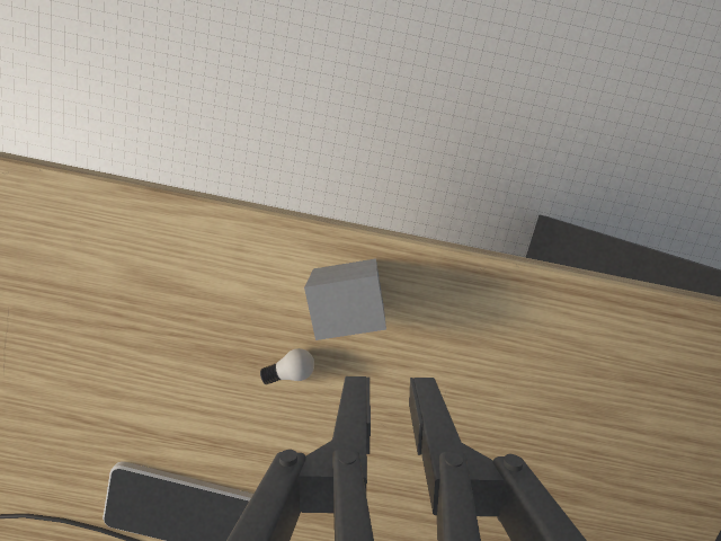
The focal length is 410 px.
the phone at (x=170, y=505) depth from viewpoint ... 36 cm
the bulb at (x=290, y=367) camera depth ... 30 cm
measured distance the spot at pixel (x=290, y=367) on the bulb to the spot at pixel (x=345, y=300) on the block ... 8 cm
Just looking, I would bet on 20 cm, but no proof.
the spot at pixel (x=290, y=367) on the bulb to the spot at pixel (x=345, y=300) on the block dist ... 8 cm
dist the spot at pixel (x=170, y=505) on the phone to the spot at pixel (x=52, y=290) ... 21 cm
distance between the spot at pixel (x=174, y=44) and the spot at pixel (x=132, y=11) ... 10 cm
